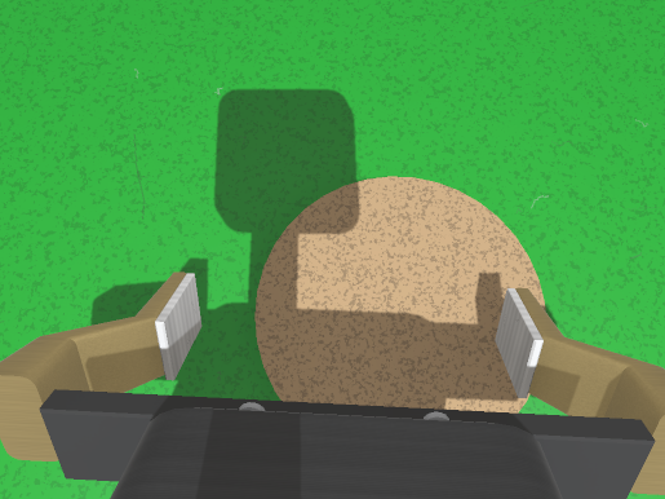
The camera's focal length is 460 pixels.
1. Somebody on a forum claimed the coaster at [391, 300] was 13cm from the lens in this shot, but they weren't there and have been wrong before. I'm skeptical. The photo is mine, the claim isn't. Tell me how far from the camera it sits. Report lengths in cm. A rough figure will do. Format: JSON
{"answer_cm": 15}
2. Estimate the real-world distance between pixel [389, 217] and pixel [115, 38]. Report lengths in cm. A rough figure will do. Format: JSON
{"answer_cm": 13}
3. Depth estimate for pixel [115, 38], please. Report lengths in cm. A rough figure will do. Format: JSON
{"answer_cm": 18}
